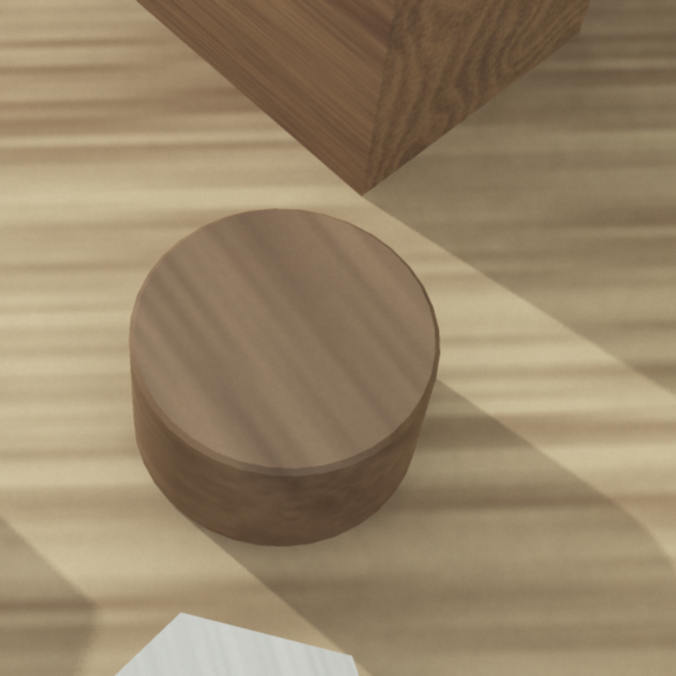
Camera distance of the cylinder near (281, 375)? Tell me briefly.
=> I'd say 8.1 inches.
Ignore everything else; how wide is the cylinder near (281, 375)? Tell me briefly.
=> It's about 1.6 inches across.
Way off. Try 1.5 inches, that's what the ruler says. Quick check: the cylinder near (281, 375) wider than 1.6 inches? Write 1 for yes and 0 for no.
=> 0
